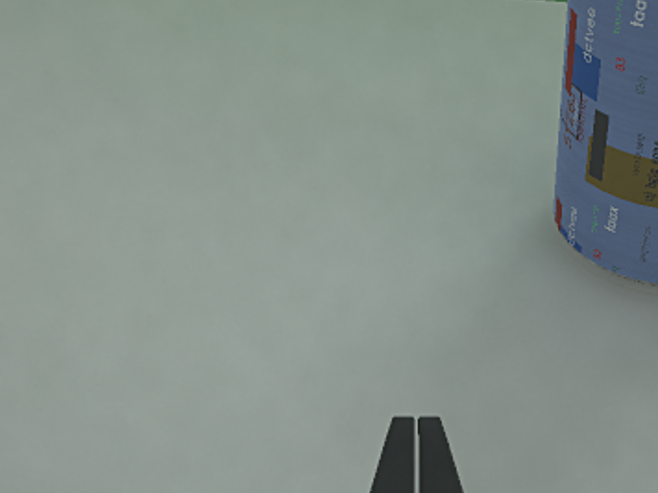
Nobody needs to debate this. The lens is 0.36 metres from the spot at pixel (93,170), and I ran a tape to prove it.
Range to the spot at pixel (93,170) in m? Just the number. 0.36
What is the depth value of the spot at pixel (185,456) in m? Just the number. 0.23
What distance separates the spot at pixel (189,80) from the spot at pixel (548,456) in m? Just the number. 0.303
